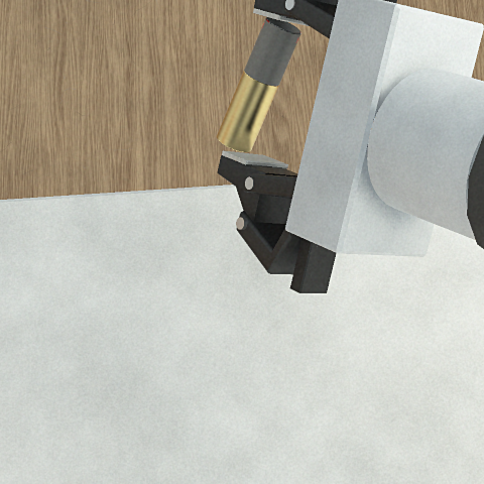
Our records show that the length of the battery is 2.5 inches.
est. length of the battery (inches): 2.5
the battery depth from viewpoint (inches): 23.9
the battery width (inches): 0.7
